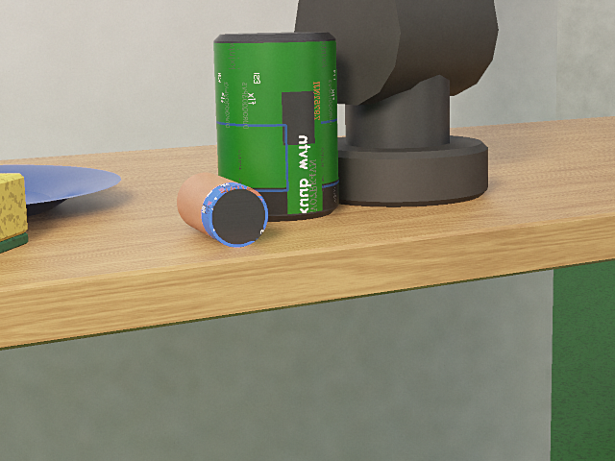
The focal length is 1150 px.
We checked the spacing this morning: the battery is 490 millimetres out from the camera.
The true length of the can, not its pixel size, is 89 millimetres.
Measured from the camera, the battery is 490 millimetres away.
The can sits 545 millimetres from the camera.
